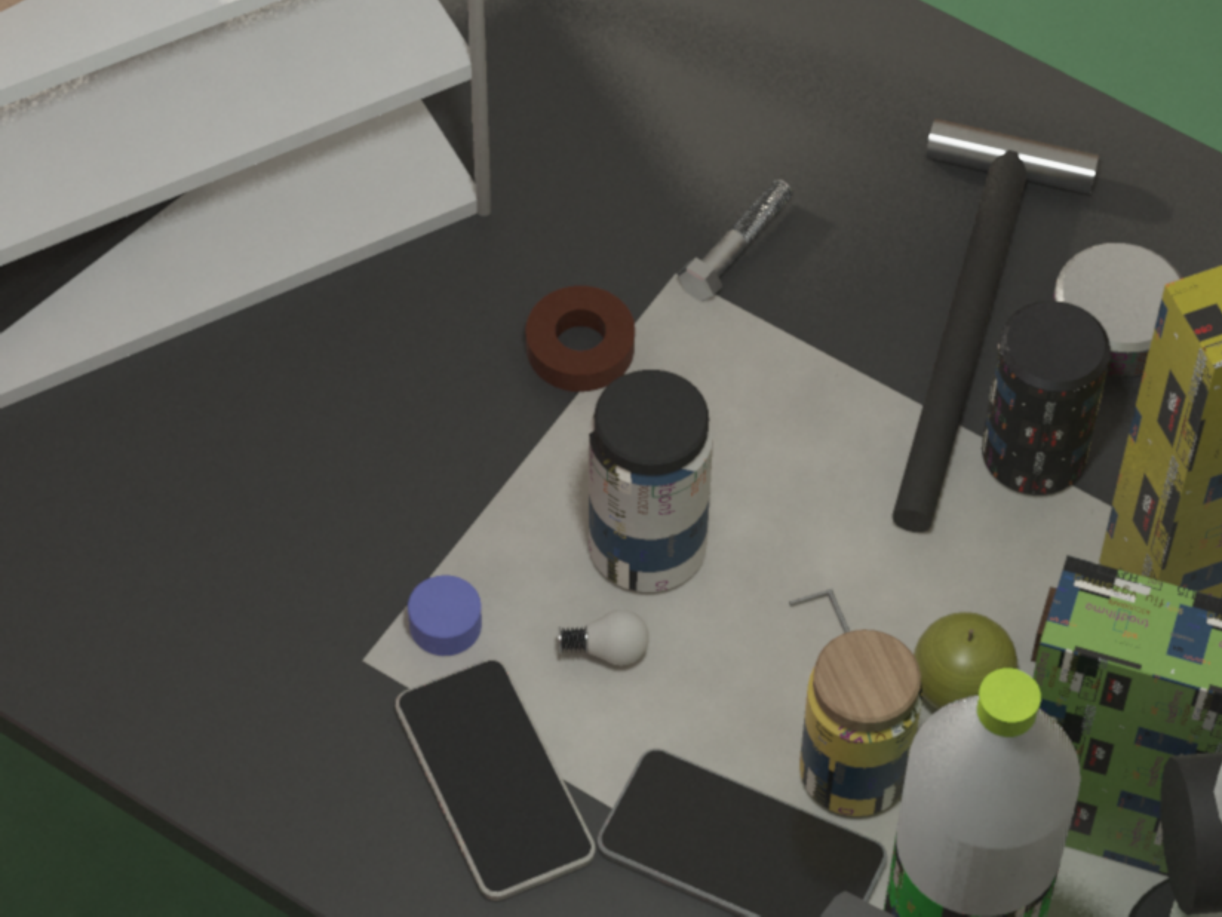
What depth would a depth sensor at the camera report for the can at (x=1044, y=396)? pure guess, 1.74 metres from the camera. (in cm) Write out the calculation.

Actual span ≈ 6.5 cm
Opposite edges: (990, 386), (1097, 409)
Apparent span = sqrt((1097 - 990)^2 + (409 - 386)^2) = 109 px
Focal length ≈ 3440 px
Distance from the camera = focal length * actual span / apparent span = 3440 * 6.5 / 109 = 205.1 cm
